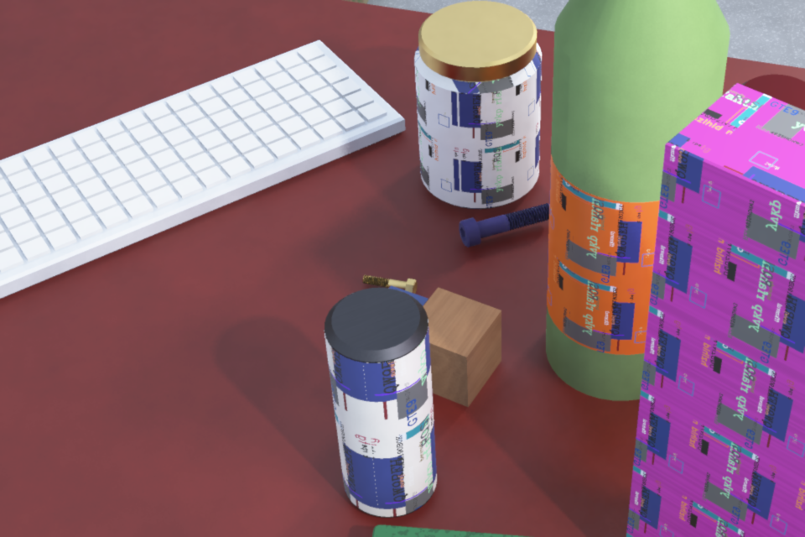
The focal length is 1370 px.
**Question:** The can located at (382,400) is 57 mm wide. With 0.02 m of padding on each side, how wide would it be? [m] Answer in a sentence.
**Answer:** It works out to 0.097 m.

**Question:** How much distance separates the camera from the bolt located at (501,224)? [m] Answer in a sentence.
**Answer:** The distance from the camera to the bolt located at (501,224) is 1.017 m.

